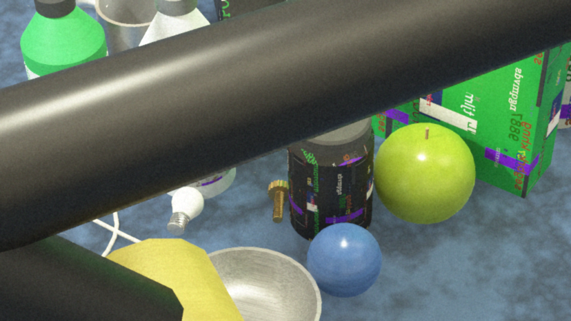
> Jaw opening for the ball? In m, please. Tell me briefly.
0.053 metres wide.
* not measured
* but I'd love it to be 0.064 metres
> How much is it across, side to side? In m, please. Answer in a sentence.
I'd put it at 0.053 metres.
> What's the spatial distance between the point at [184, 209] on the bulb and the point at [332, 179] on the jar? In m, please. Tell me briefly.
approx 0.128 metres
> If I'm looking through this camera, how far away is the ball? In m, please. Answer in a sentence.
That's 0.864 metres.
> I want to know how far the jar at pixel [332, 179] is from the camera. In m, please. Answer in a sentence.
The camera is 0.878 metres from the jar at pixel [332, 179].
